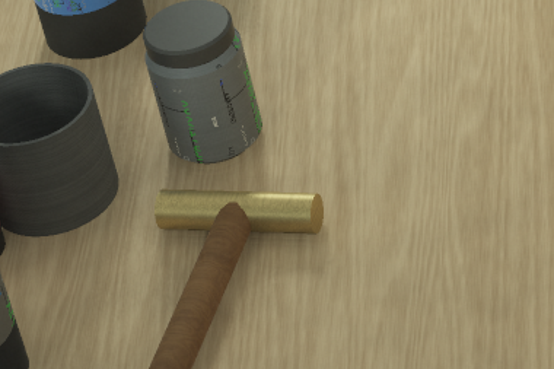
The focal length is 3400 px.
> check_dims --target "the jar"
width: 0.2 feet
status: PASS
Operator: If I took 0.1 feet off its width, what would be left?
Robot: Going by the figure you gave, it's 0.1 feet.
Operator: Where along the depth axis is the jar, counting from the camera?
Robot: The jar sits 6.9 feet from the camera.
